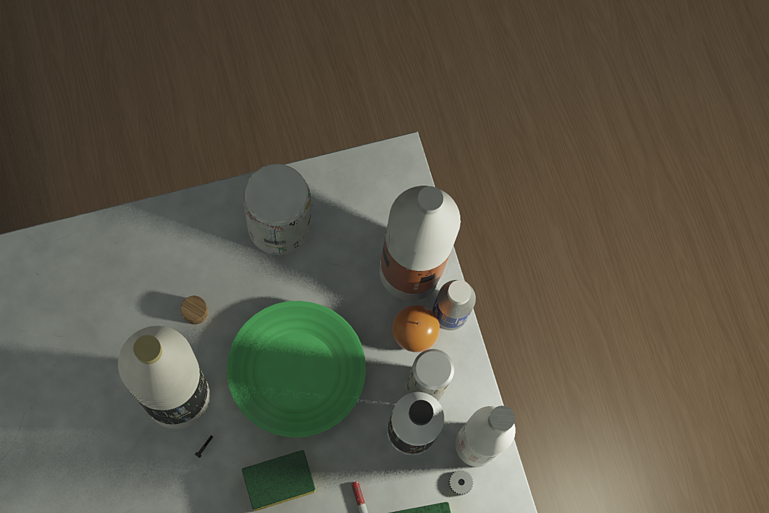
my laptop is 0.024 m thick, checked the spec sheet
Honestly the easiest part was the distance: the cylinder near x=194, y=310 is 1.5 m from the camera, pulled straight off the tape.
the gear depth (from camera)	1.5 m
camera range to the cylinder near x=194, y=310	1.5 m
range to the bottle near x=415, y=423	1.4 m
